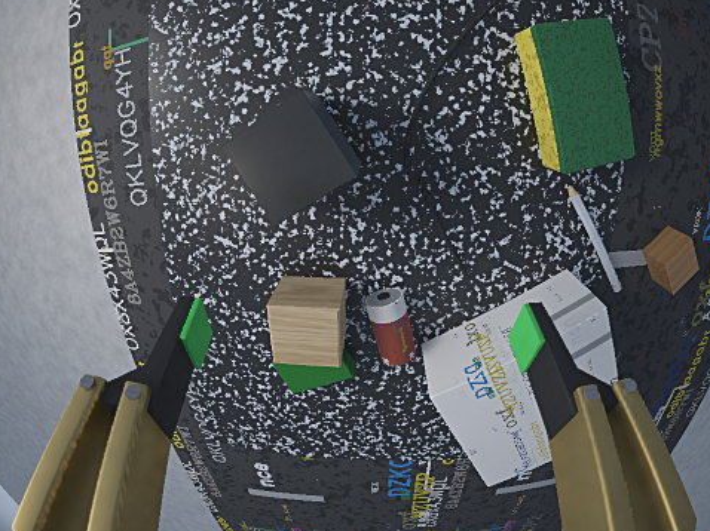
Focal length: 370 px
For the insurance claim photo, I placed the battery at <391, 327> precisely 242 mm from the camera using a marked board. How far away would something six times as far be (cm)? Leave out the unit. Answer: 145.2
